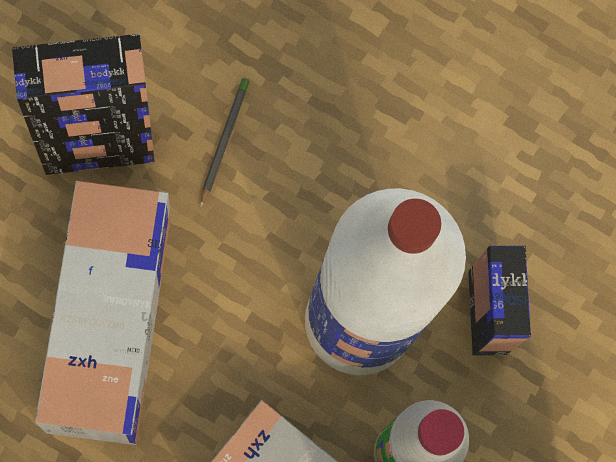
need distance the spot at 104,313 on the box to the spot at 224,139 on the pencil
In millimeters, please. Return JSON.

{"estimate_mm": 196}

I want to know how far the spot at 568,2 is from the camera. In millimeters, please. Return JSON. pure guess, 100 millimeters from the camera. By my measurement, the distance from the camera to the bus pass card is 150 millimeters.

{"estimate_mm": 1203}

